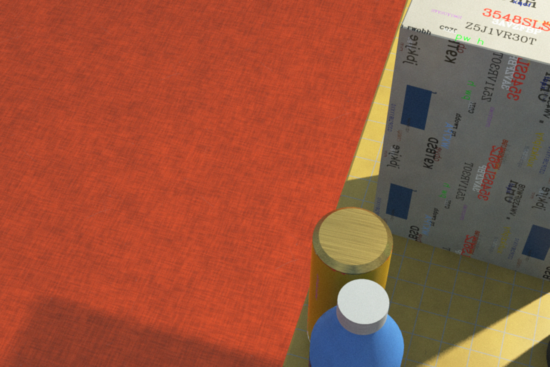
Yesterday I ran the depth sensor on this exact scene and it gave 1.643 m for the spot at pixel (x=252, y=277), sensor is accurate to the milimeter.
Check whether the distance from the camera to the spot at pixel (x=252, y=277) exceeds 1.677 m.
No.

